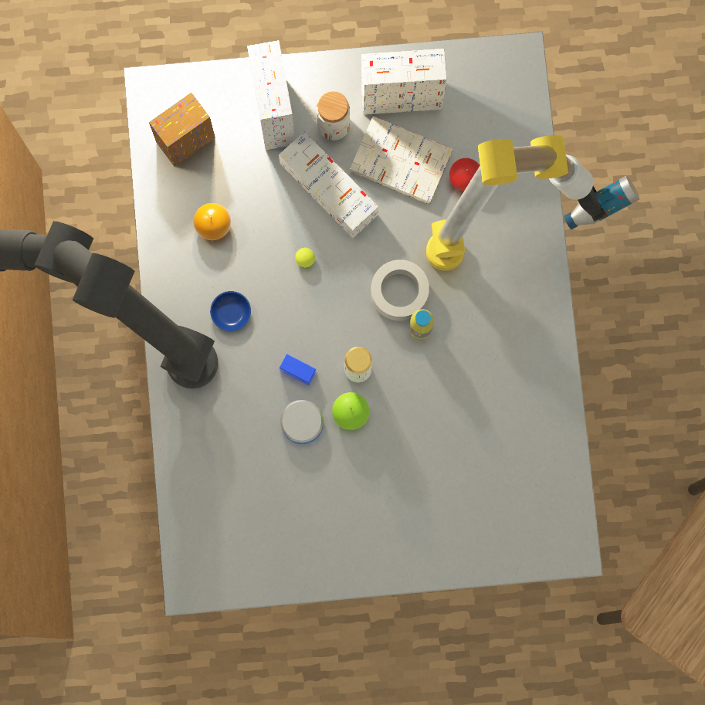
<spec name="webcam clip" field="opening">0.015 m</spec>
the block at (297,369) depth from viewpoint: 3.87 m.
